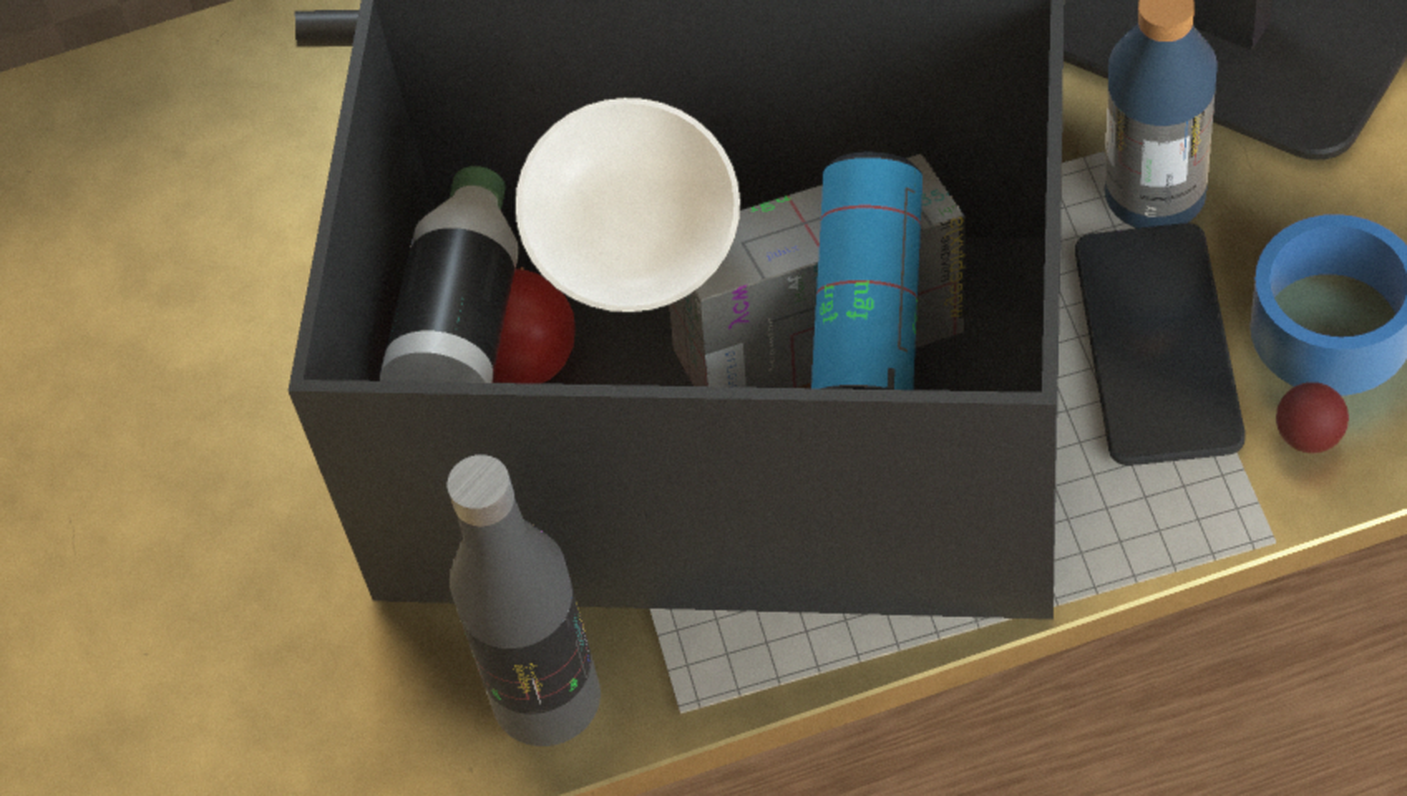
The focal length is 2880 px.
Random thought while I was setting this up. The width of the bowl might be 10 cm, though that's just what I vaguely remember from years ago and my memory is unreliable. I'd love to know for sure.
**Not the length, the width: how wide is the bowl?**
About 12 cm.

